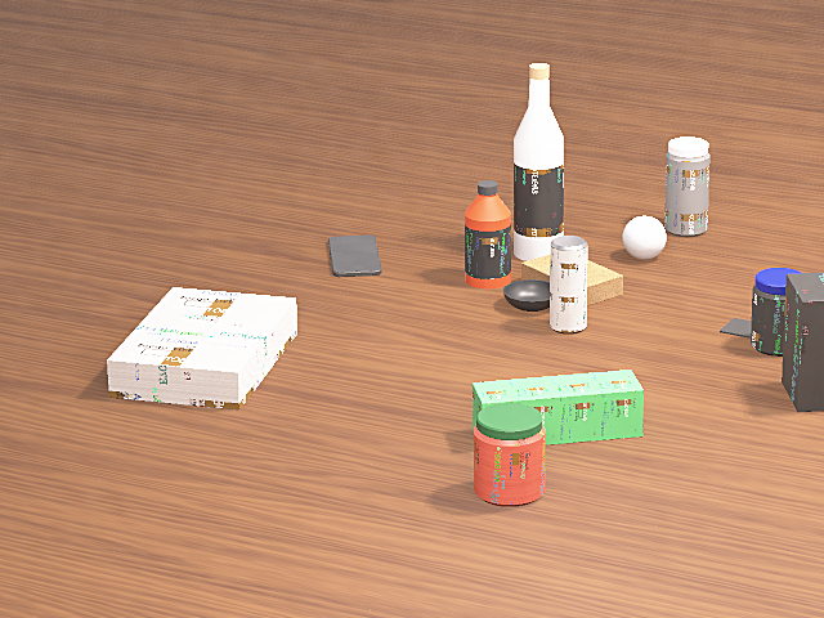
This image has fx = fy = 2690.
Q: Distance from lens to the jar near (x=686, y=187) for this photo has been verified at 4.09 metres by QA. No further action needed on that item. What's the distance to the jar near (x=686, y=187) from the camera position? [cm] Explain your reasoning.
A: Distance = 409.0 cm (given)
There's nothing to calculate: the depth is 409.0 cm.
